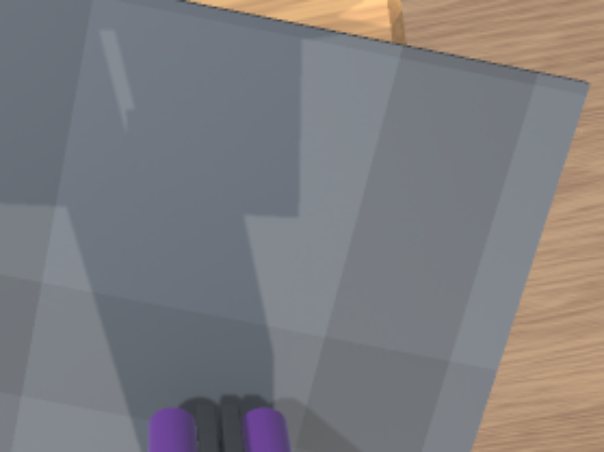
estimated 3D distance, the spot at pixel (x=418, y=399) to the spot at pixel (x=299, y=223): 3 cm
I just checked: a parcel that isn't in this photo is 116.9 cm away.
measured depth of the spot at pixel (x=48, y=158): 14.7 cm
